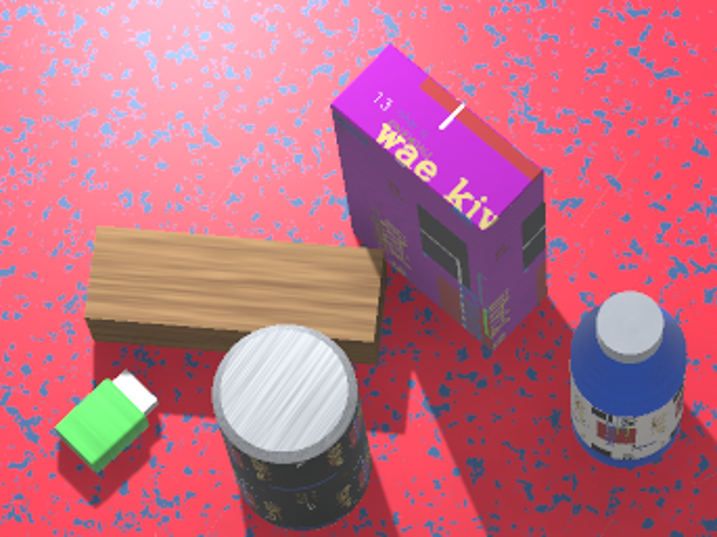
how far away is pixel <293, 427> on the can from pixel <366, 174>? 0.13 m
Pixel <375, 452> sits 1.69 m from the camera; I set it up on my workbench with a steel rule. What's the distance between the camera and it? 1.69 m
